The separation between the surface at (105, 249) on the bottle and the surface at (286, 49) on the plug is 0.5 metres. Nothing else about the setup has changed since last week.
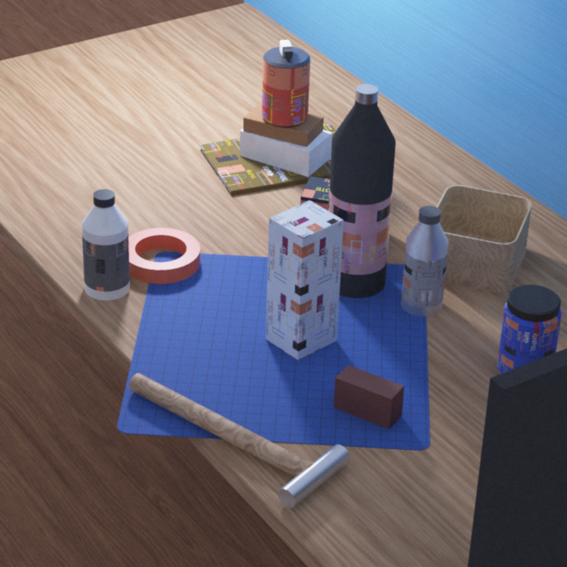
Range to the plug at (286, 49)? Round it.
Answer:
Roughly 2.7 metres.
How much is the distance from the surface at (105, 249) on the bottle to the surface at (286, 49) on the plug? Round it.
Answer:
0.5 metres.
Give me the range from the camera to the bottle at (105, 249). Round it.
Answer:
Roughly 2.4 metres.
